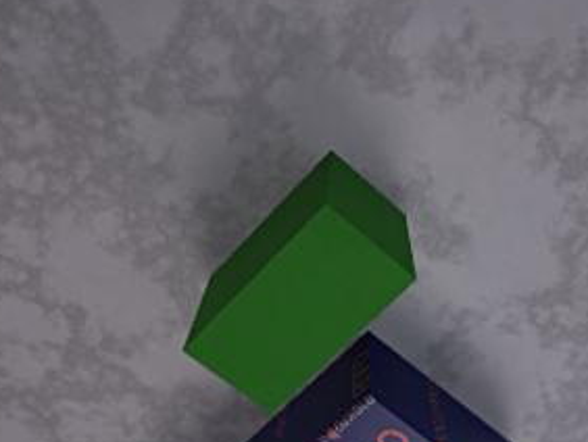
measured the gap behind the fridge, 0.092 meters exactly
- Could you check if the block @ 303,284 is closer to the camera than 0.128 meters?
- No.
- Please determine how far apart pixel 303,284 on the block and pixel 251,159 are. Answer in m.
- 0.048 meters.
